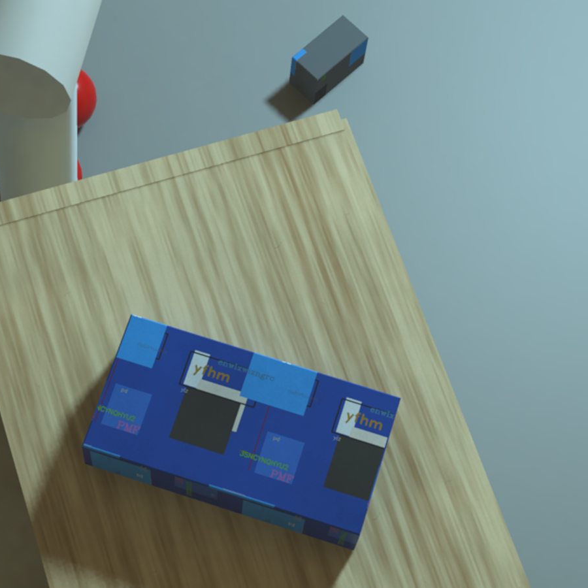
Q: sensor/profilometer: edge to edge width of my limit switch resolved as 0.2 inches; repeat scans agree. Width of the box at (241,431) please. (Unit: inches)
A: ~3.3 inches.
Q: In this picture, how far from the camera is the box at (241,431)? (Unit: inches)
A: ~34.5 inches.
